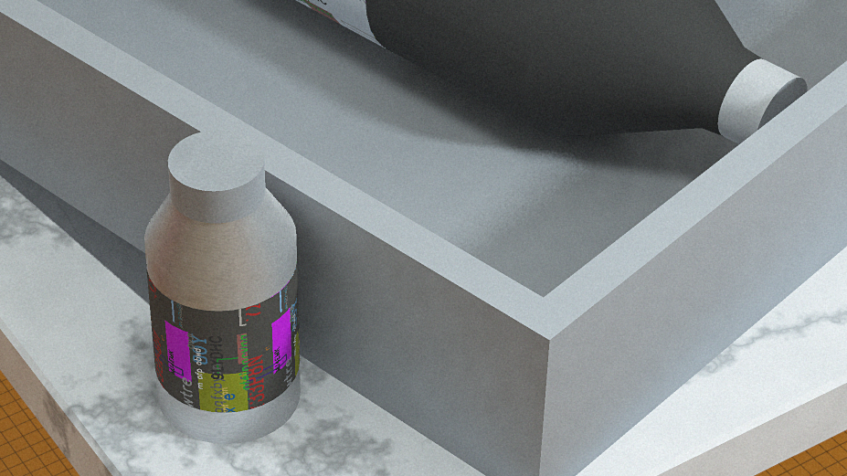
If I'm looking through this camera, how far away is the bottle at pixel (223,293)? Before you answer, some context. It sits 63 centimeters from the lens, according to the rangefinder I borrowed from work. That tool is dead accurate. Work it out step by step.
Distance ≈ 63.0 cm (your figure)
Answer: 63.0 cm
